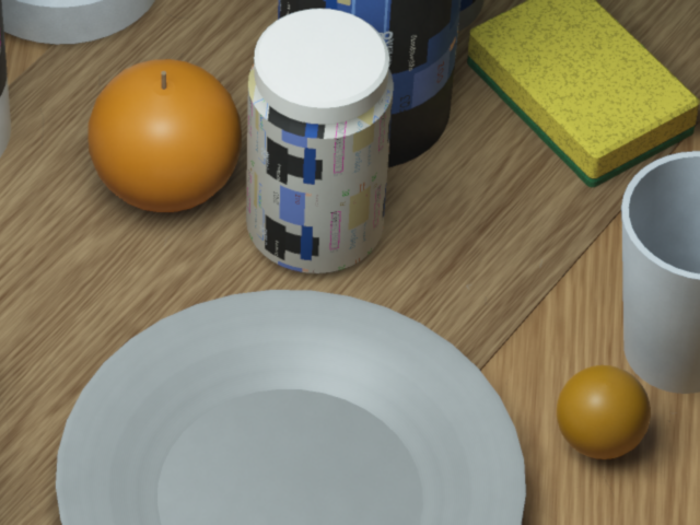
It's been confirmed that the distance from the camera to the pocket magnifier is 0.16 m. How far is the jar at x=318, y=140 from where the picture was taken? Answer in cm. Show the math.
True span ≈ 6.5 cm
Endpoints: (248, 139), (389, 143)
Span in the image = √((389 − 248)² + (143 − 139)²) = 141 px
Focal length ≈ 3020 px
Depth = focal length × true span / span in the image = 3020 × 6.5 / 141 = 139.2 cm
